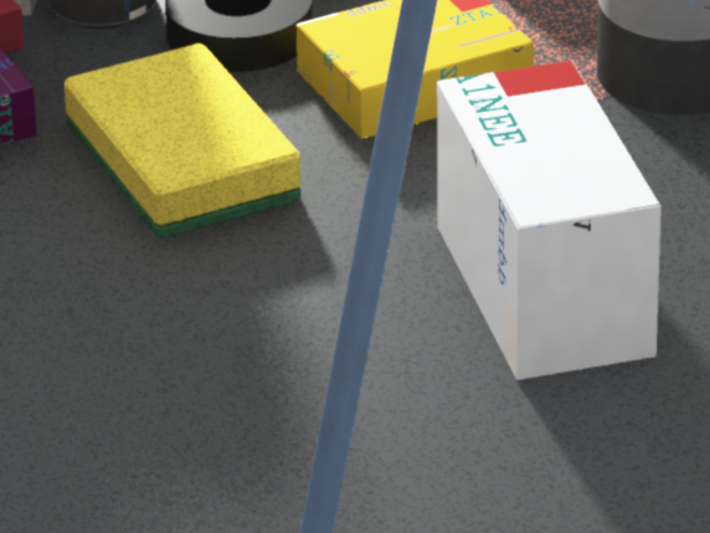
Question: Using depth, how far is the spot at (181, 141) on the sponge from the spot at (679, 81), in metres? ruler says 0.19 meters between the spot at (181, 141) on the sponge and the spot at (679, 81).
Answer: 0.19 meters

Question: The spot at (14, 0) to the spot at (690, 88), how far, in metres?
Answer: 0.26 meters

